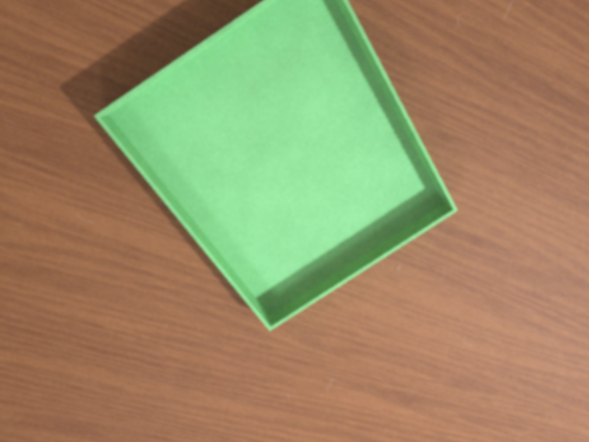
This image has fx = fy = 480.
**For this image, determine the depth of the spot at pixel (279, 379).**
Roughly 35.7 cm.

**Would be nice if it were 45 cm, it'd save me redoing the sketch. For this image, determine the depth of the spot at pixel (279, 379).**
Somewhere near 35.7 cm.

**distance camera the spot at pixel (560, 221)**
Depth: 33.9 cm.

